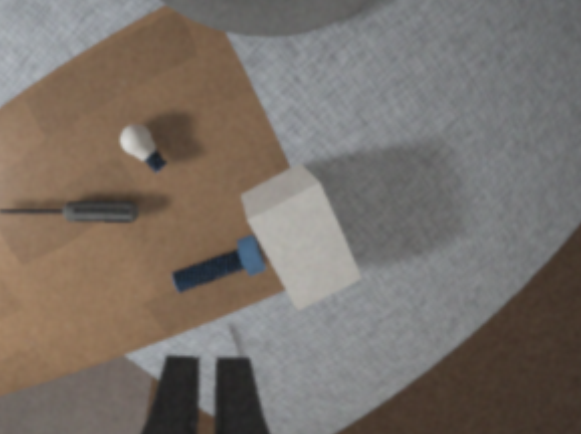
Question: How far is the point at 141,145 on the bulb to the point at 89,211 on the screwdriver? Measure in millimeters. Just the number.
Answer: 68

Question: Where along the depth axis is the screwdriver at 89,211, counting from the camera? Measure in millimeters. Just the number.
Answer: 275

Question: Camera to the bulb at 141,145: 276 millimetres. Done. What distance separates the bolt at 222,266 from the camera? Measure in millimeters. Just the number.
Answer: 324

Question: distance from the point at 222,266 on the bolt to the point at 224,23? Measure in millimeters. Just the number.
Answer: 191

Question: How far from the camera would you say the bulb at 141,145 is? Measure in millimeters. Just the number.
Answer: 276

